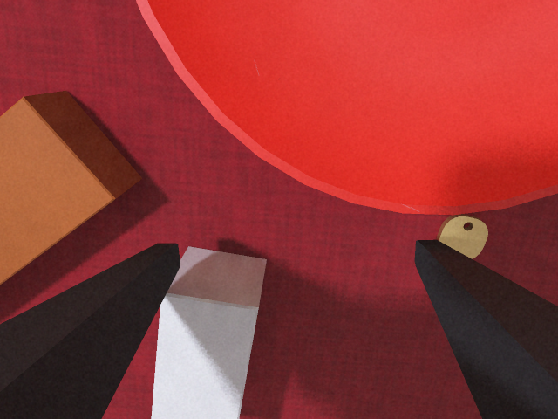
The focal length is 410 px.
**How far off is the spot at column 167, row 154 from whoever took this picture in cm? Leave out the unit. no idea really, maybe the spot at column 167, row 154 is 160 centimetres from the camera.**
17.1

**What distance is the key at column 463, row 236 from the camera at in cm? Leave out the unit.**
17.4

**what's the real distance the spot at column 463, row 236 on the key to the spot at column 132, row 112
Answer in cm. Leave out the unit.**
14.6

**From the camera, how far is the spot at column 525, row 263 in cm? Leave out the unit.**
18

